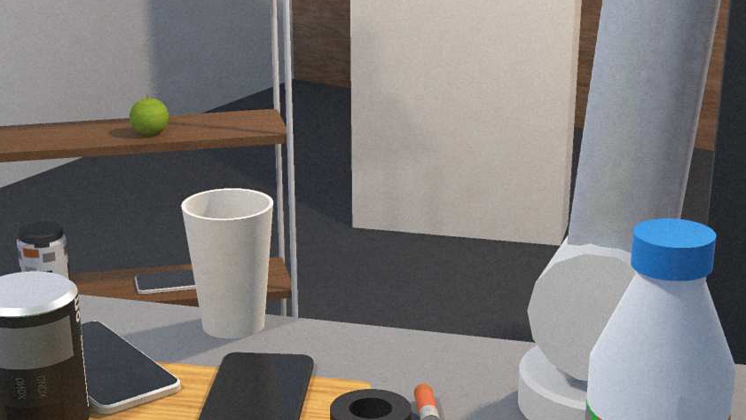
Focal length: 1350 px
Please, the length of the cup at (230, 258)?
Roughly 128 millimeters.
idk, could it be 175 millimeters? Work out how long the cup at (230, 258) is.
Roughly 128 millimeters.
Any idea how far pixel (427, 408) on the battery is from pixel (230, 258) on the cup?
Roughly 219 millimeters.
